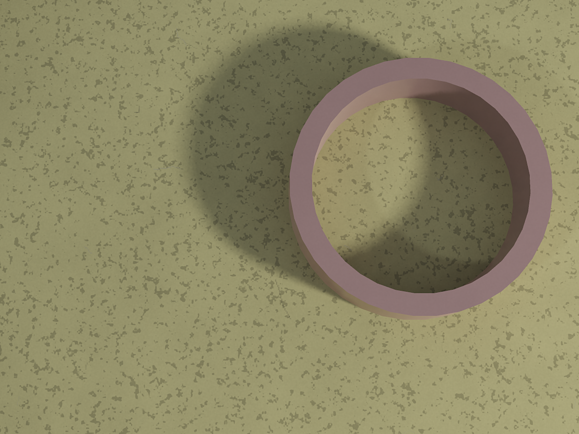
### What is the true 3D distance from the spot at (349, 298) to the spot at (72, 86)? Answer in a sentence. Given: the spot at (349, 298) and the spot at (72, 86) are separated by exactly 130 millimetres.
I'll go with the given 130 millimetres.

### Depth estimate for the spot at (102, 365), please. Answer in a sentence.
The camera is 337 millimetres from the spot at (102, 365).

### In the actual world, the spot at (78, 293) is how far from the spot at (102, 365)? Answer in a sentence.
I get 27 millimetres.

